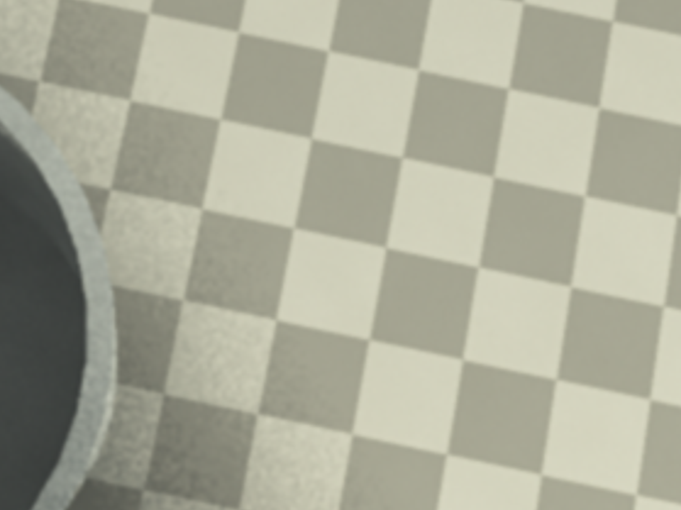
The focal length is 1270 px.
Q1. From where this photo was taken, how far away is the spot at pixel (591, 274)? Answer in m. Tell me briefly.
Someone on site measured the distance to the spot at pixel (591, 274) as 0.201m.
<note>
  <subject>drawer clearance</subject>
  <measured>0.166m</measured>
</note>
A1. The depth of the spot at pixel (591, 274) is 0.201m.

